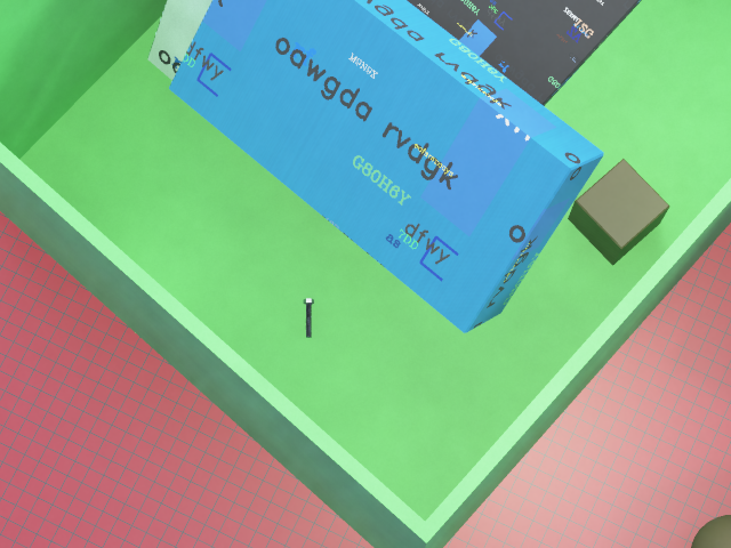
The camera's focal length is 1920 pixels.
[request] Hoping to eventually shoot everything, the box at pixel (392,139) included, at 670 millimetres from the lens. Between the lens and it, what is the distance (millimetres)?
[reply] approx. 817 millimetres
